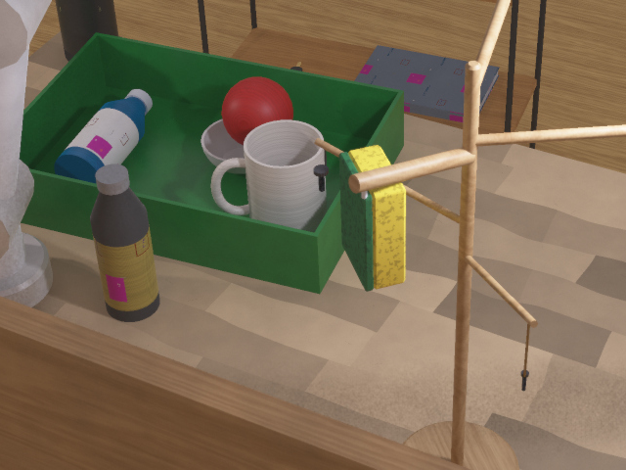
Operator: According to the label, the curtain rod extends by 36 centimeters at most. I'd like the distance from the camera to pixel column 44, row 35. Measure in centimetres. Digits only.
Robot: 349.9
